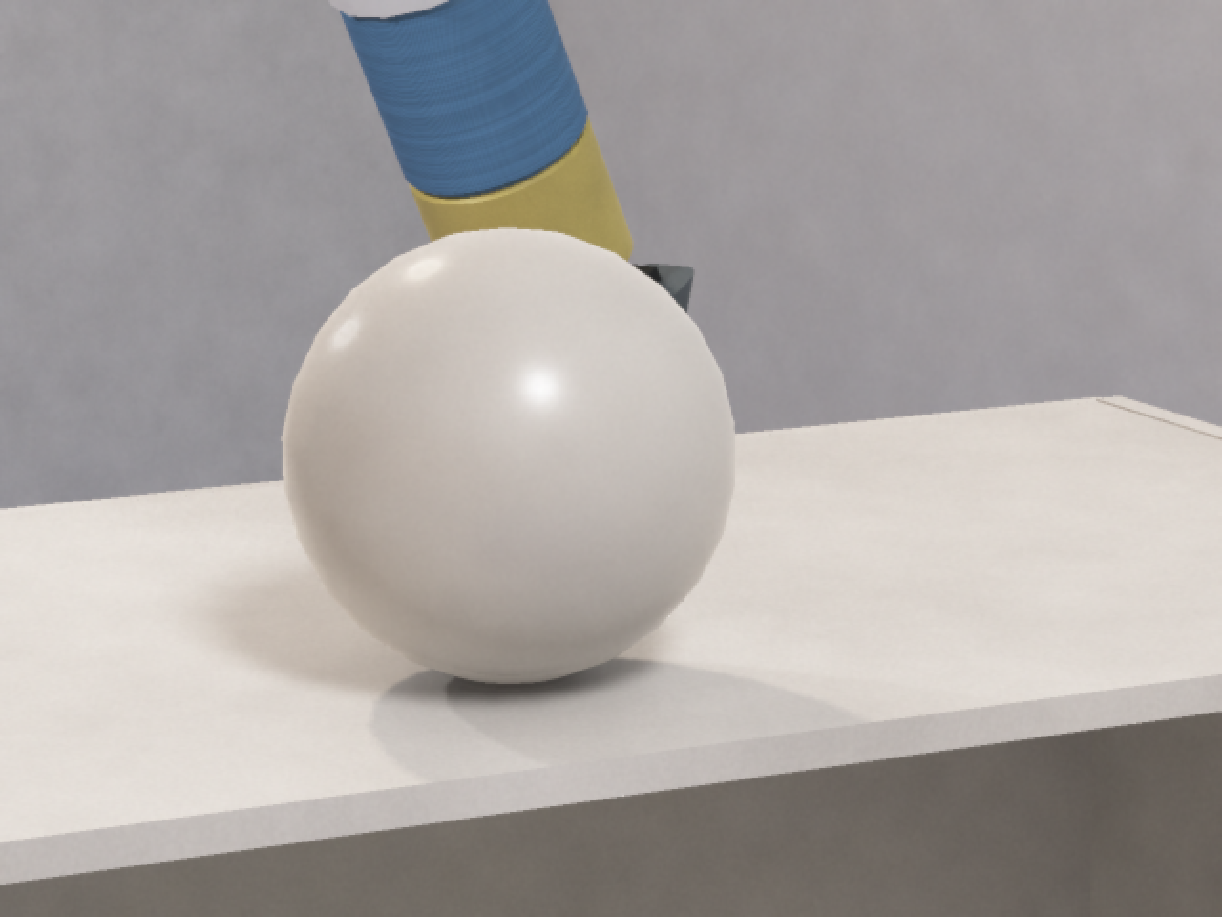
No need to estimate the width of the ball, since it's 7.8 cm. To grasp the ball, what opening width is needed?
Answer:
7.8 cm
